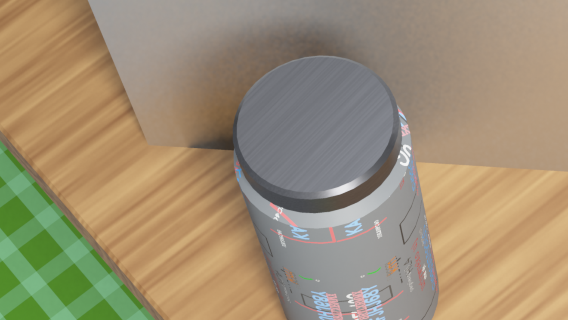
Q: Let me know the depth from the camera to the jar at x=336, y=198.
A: 28.9 in
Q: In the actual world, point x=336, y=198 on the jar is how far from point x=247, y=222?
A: 7 in
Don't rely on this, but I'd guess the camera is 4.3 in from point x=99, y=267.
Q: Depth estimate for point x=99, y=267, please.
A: 74.8 in
